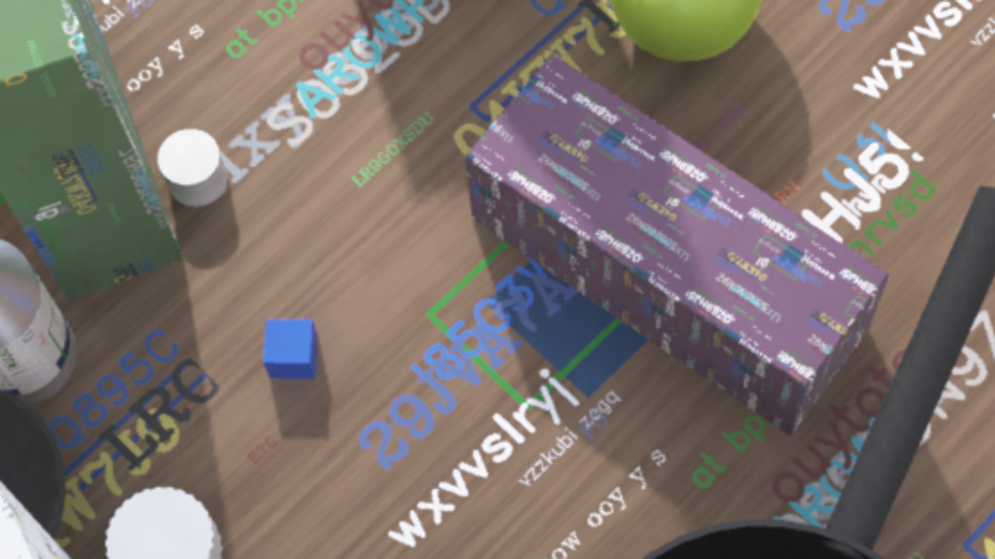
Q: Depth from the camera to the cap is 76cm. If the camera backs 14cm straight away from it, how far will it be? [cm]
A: It works out to 90cm.
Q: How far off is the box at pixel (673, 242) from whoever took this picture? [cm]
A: The depth is 76cm.
